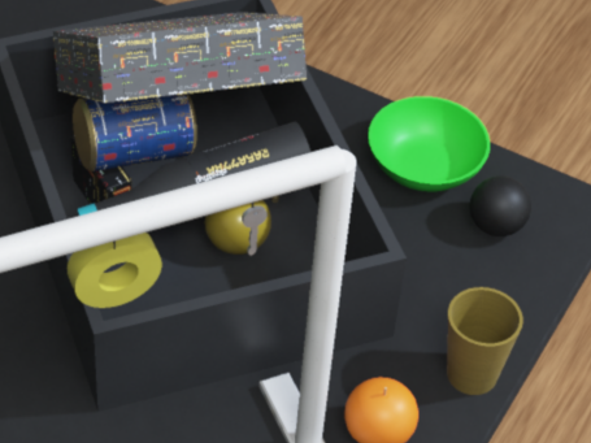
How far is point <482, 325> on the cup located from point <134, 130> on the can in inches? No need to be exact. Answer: Approximately 15in.
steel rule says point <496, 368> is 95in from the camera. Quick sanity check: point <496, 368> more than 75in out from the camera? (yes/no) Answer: Yes.
